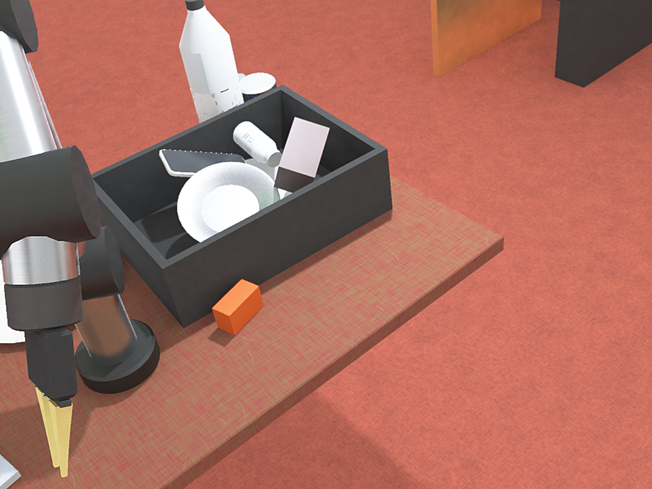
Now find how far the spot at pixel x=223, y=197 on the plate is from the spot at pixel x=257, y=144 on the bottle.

12.8 centimetres.

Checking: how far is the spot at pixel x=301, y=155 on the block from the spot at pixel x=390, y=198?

17.6 centimetres.

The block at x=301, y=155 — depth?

119.6 centimetres.

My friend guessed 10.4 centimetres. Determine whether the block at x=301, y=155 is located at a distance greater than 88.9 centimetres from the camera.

Yes.

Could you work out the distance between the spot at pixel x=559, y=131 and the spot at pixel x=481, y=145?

28.5 centimetres.

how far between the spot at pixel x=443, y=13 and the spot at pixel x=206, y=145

196.2 centimetres.

